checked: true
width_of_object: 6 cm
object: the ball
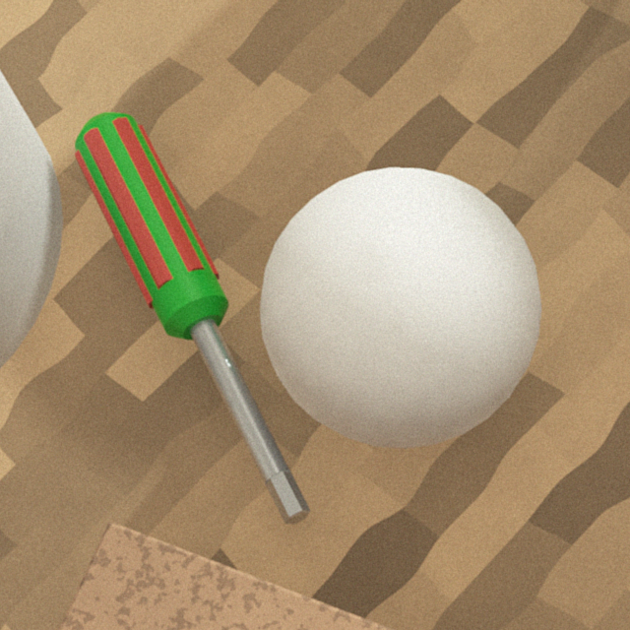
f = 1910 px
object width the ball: 6 cm
